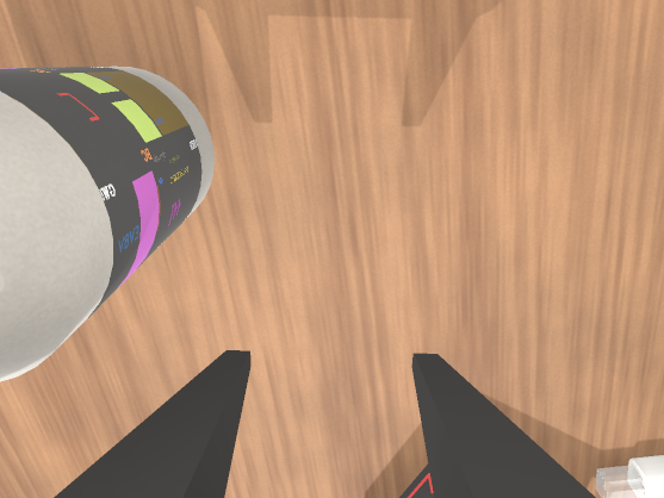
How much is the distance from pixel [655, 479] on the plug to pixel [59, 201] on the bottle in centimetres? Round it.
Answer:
23
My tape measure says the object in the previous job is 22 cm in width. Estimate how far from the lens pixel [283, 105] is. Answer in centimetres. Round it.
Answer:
14
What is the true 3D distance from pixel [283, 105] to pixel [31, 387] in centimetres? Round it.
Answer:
16
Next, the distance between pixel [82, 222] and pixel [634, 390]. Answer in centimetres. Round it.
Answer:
20
